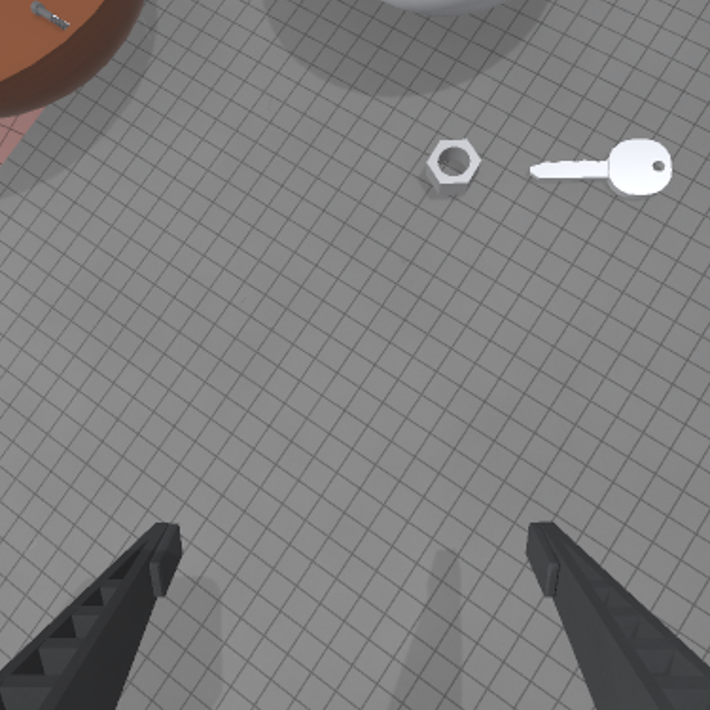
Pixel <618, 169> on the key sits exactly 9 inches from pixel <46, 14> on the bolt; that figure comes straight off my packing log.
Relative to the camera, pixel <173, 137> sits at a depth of 9 inches.
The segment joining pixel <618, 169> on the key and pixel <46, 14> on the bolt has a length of 9 inches.
